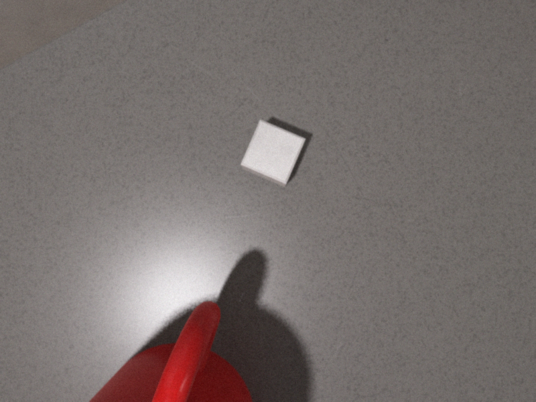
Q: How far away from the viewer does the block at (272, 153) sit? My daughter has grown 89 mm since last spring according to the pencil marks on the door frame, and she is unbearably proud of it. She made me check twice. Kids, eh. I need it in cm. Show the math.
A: Physical size ≈ 2.3 cm
Edge pixels: (250, 143), (295, 163)
Size in the image = √((295 - 250)² + (163 - 143)²) = 49 px
Focal length ≈ 410 px
Distance = focal length × physical size / size in the image = 410 × 2.3 / 49 = 19.2 cm
